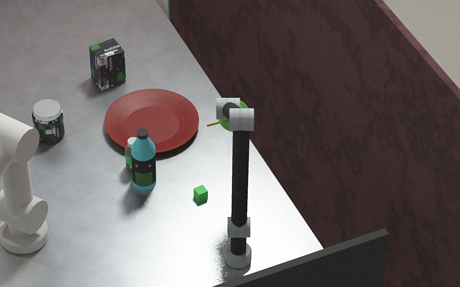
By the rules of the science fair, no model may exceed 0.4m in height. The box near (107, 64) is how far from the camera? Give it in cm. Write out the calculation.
Actual size: about 10.1 cm
Opposite edges: (90, 65), (124, 63)
Size in pixels = sqrt((124 - 90)^2 + (65 - 63)^2) = 34 px
Focal length: about 1370 px
Distance from the camera = focal length * actual size / size in pixels = 1370 * 10.1 / 34 = 407.0 cm
